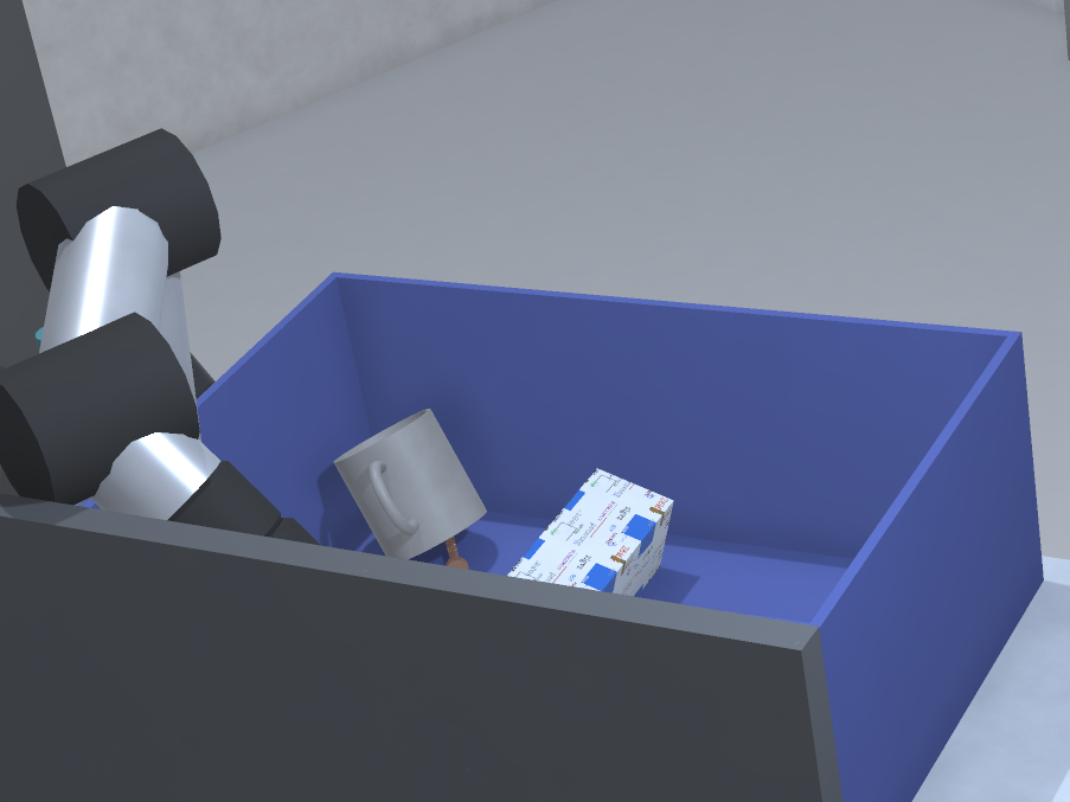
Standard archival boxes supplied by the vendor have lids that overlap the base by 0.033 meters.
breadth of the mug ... 0.09 meters.
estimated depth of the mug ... 2.38 meters.
